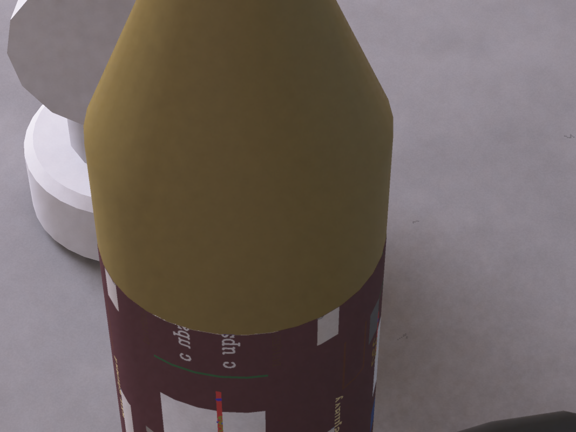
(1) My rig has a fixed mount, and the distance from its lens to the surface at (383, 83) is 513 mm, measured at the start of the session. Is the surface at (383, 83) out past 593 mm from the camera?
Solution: no
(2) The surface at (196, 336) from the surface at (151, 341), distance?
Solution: 13 mm
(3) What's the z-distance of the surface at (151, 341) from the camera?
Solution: 290 mm
